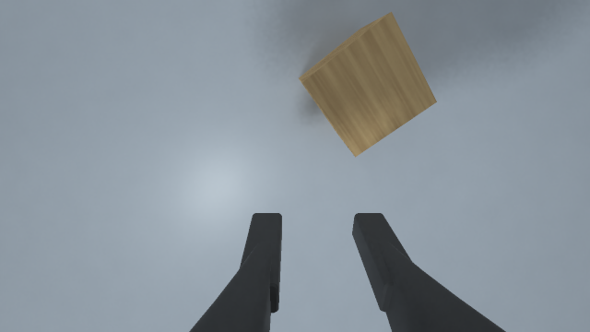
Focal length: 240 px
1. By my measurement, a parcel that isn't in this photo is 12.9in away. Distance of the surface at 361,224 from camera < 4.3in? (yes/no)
yes
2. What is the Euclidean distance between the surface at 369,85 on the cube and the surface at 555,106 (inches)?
4.7in or so.
